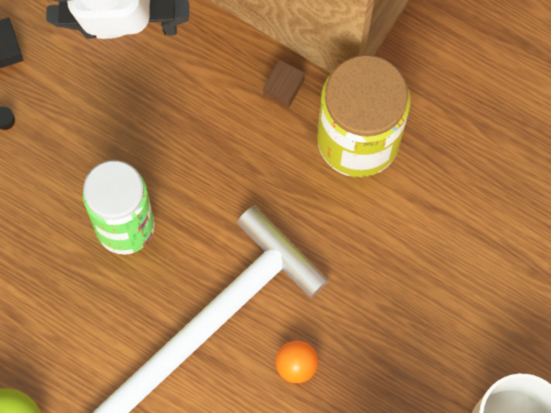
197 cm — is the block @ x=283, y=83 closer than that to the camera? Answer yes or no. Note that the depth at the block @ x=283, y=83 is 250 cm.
no
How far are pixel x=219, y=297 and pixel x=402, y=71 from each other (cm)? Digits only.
43
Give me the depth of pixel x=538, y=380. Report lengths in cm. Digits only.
231
